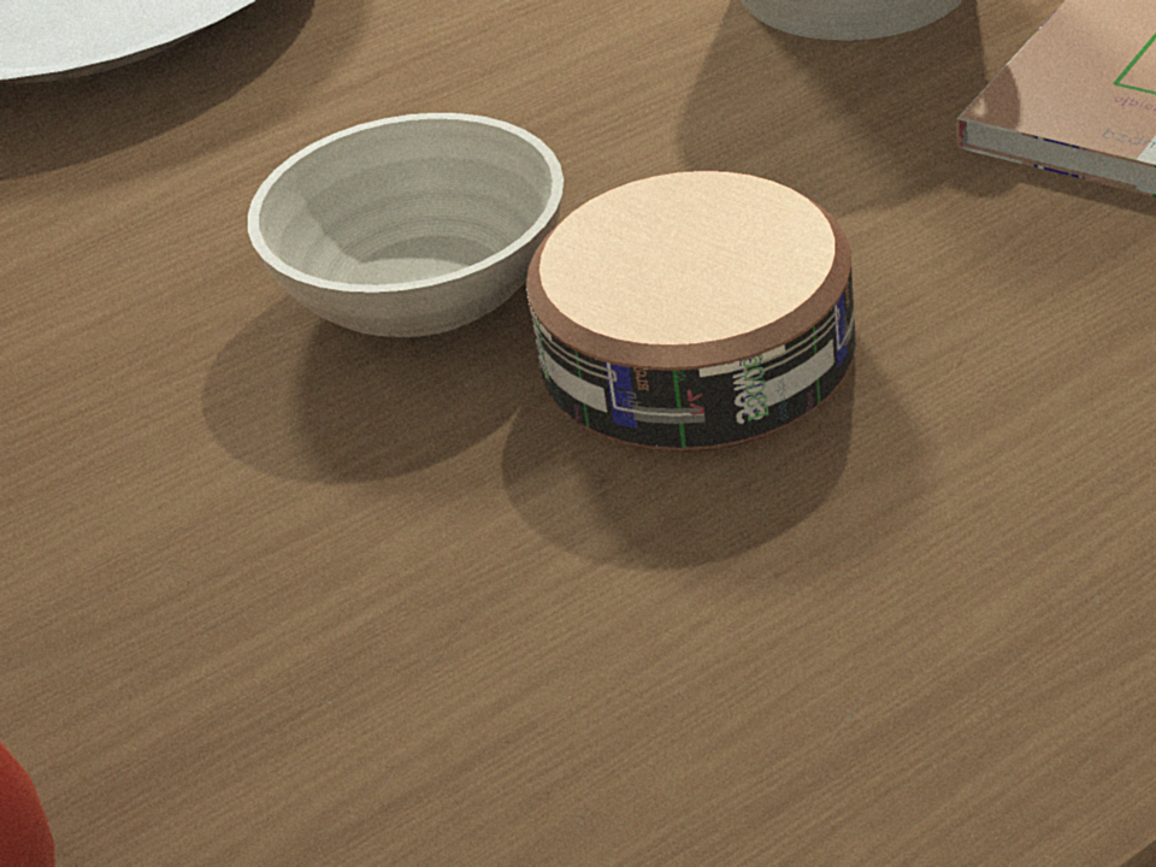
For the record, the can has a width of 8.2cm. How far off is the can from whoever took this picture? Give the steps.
Real size = 8.2 cm (as stated)
Endpoints: (532, 321), (853, 302)
Size in the image = sqrt((853 - 532)^2 + (321 - 302)^2) = 322 px
Focal length ≈ 2250 px
Depth = focal length * real size / size in the image = 2250 * 8.2 / 322 = 57.3 cm
